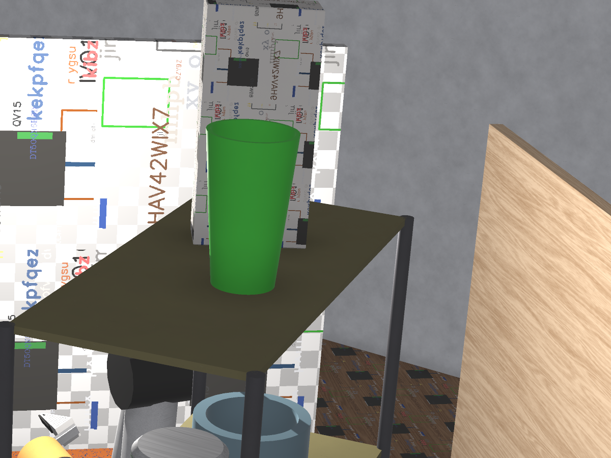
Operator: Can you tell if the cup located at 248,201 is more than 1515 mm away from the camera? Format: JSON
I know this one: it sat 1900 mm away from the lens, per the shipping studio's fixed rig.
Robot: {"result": true}
